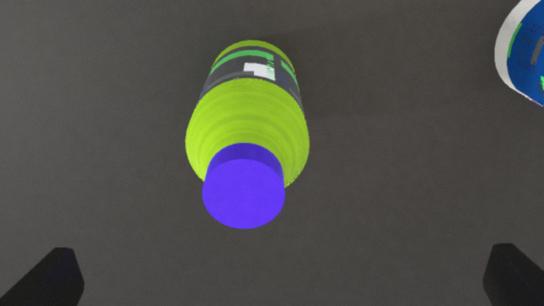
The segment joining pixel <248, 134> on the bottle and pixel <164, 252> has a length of 202 millimeters.
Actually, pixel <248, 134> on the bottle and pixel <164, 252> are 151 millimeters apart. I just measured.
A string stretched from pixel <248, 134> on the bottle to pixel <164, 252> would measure 151 millimeters.
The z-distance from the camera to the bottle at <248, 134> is 120 millimeters.
